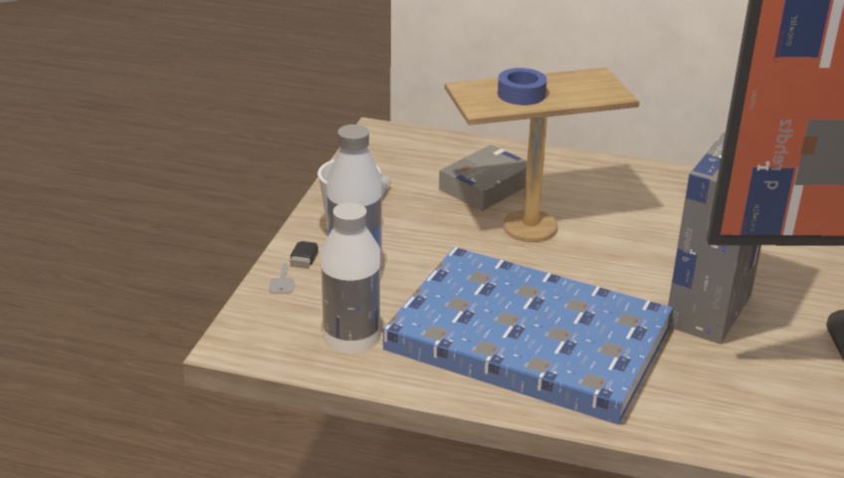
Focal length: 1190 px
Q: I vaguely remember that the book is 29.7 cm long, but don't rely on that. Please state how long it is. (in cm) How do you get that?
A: Distance from the camera ~ 112.9 cm
Endpoints: (414, 292), (648, 367)
Size in pixels = sqrt((648 - 414)**2 + (367 - 292)**2) = 246 px
Real size = distance from the camera * size in pixels / focal length = 112.9 * 246 / 1190 = 23.3 cm
